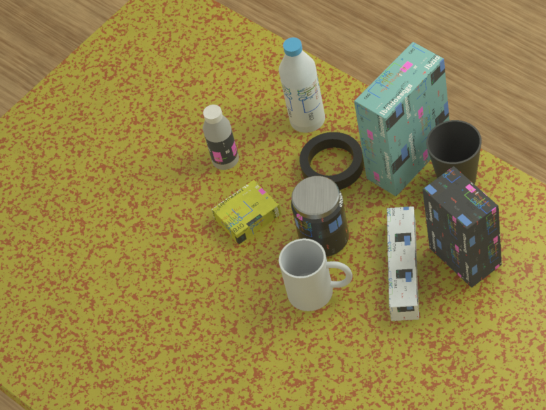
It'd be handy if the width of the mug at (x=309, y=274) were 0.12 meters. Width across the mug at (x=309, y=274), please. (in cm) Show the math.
Depth ≈ 245.6 cm
Edges: (282, 248), (331, 296)
Size in the image = √((331 − 282)² + (296 − 248)²) = 69 px
Focal length ≈ 1580 px
Physical size = depth × size in the image / focal length = 245.6 × 69 / 1580 = 10.7 cm
